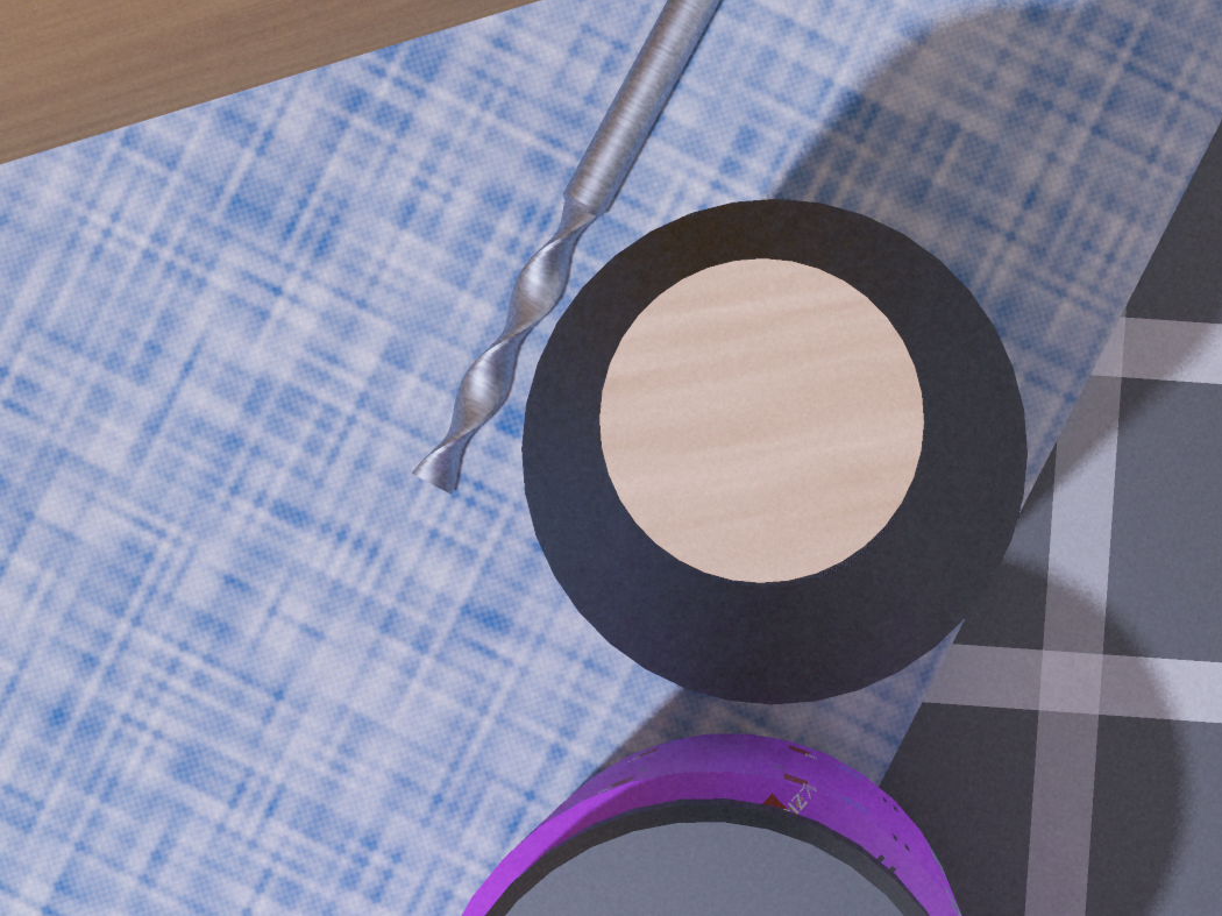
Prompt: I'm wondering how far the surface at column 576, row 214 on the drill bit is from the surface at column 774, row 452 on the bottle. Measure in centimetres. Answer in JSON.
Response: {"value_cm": 23.2}

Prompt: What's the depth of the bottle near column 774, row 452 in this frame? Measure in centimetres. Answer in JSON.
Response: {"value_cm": 33.1}

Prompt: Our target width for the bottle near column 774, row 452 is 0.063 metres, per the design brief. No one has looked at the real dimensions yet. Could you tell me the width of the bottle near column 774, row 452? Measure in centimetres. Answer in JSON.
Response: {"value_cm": 5.9}

